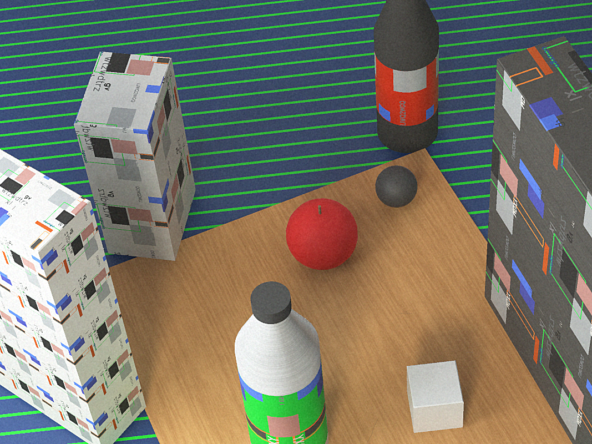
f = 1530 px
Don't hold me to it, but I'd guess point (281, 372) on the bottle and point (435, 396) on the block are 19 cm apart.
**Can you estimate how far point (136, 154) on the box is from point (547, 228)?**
Roughly 37 cm

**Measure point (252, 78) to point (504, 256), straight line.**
Roughly 40 cm

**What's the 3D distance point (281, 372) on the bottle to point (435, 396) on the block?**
Roughly 17 cm

